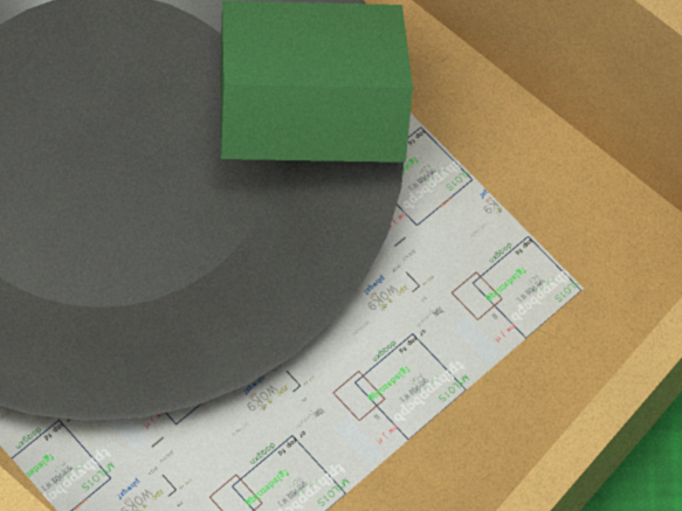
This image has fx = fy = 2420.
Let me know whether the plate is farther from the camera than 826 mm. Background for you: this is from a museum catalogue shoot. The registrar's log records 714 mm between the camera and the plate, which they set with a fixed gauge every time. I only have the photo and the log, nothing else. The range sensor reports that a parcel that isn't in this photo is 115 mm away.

no

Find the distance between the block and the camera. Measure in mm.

It's 668 mm away.

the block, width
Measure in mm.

53 mm wide.

